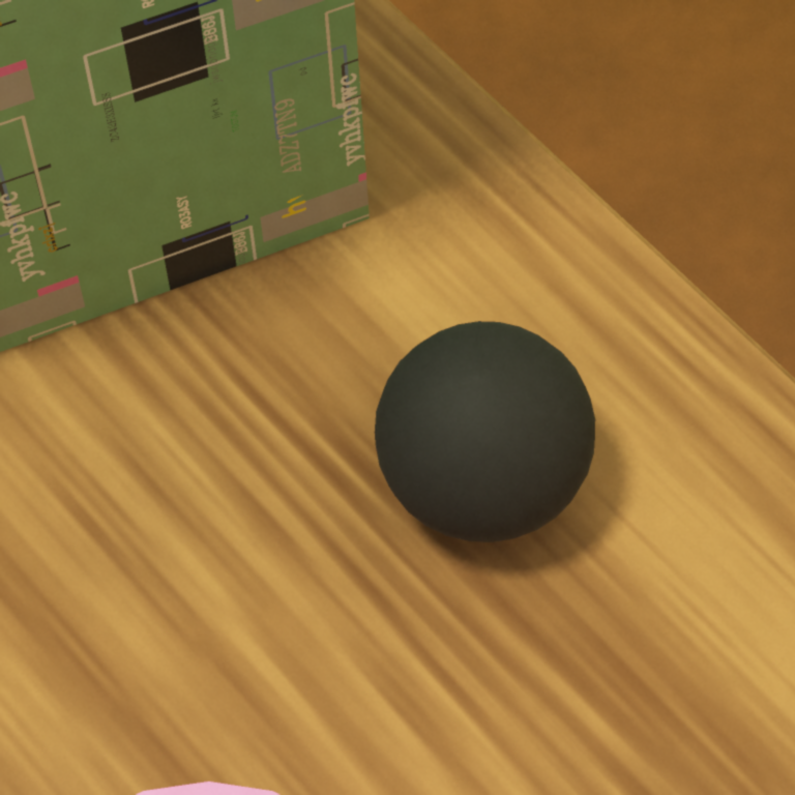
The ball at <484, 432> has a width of 4.3 centimetres.
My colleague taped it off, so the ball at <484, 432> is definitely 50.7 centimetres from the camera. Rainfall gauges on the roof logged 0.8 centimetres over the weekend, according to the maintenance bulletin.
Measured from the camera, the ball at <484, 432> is 50.7 centimetres away.
